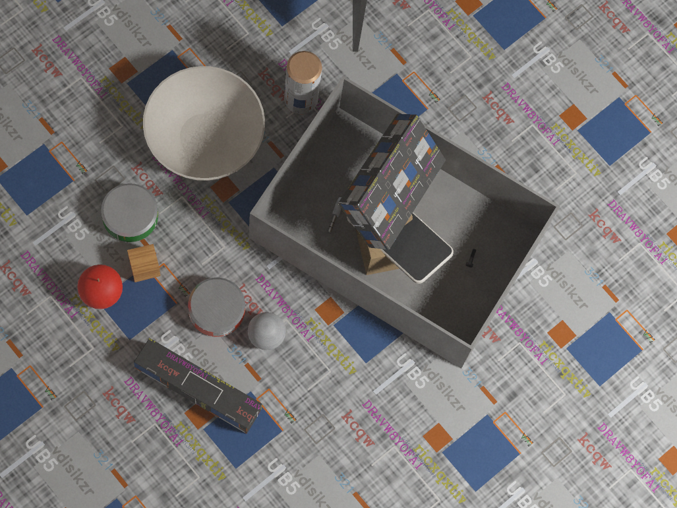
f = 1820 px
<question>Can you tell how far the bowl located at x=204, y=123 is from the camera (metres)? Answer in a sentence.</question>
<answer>Relative to the camera, the bowl located at x=204, y=123 sits at a depth of 2.83 meters.</answer>
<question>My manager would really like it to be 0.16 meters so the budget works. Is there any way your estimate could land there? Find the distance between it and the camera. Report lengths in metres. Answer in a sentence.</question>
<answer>The depth at the bowl located at x=204, y=123 is 2.83 meters.</answer>
